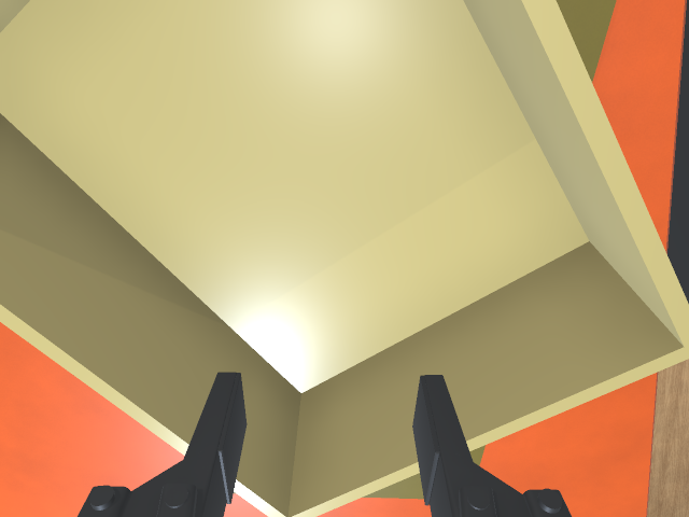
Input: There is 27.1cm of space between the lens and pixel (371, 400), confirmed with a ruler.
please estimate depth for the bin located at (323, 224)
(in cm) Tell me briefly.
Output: The distance from the camera to the bin located at (323, 224) is 25.3cm.
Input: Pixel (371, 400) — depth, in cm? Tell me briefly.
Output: The z-distance from the camera to pixel (371, 400) is 27.1cm.
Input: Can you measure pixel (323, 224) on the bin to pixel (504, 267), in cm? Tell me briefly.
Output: As the crow flies, pixel (323, 224) on the bin to pixel (504, 267) is 10.3cm.
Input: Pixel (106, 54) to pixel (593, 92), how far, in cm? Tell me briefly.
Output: A straight line from pixel (106, 54) to pixel (593, 92) would be 19.5cm long.
